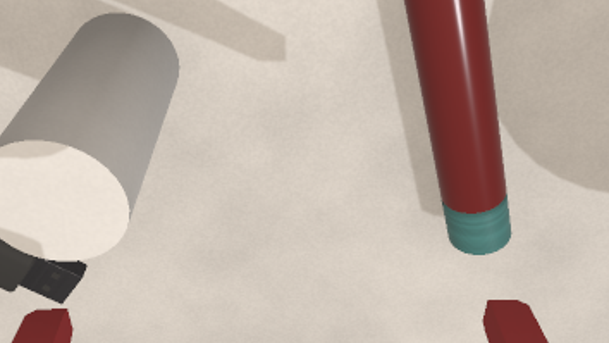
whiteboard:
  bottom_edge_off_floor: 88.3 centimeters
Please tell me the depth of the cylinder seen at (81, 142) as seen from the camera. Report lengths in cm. It's 8.5 centimeters away.
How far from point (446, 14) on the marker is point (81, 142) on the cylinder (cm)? roughly 6.4 centimeters
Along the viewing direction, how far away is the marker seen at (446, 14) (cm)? That's 10.6 centimeters.
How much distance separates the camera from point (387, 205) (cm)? Roughly 15 centimeters from the viewpoint.
